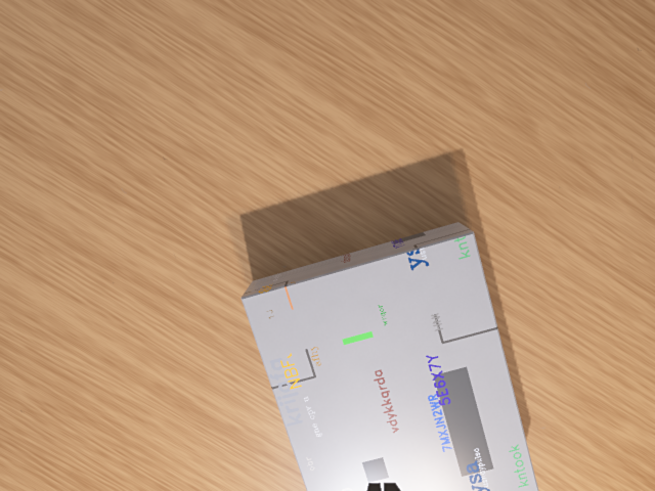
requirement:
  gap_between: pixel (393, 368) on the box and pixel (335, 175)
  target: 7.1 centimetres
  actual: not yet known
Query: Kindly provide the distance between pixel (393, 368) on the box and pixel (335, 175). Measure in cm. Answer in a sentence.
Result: The vector from pixel (393, 368) on the box to pixel (335, 175) has a length of 10.5 centimetres.
